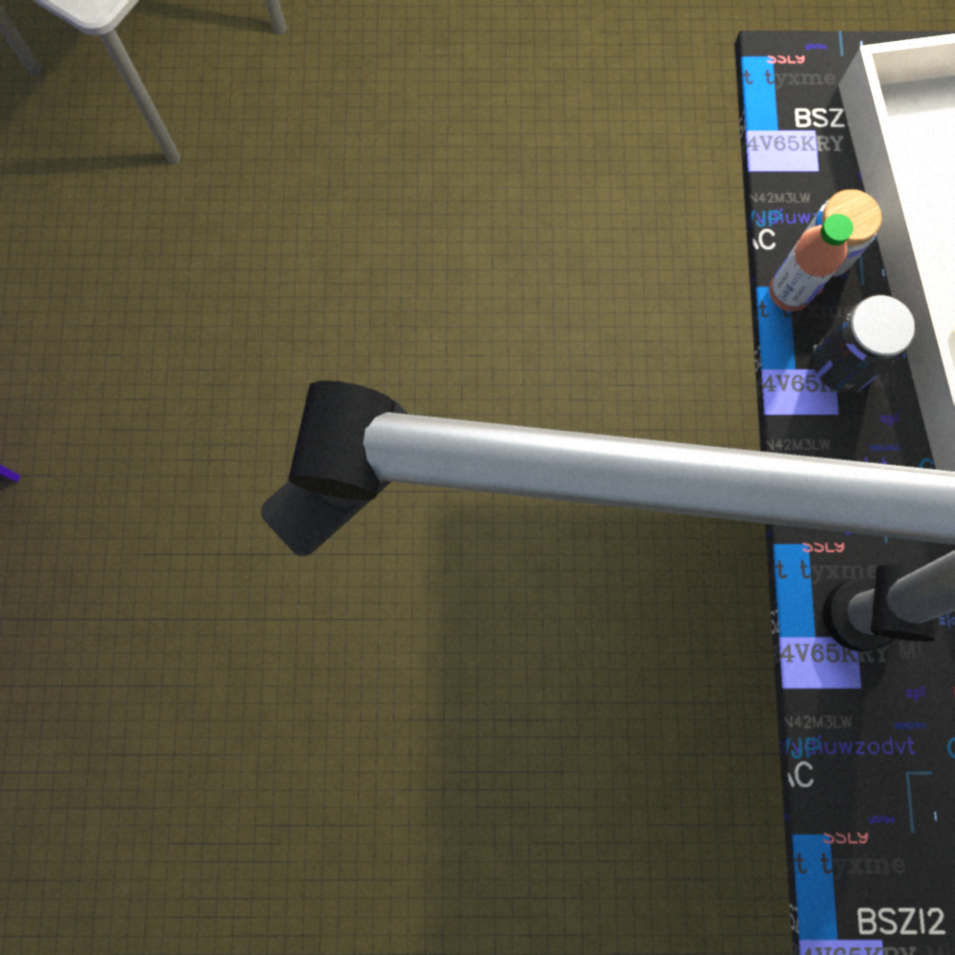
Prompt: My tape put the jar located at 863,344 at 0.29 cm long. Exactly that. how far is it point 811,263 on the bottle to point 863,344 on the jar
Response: About 10.4 cm.

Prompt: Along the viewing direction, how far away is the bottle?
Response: About 109.6 cm.

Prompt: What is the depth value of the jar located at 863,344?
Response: About 107 cm.

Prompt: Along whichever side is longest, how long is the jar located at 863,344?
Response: About 12.7 cm, going by the photo. Is 0.29 cm a typo?

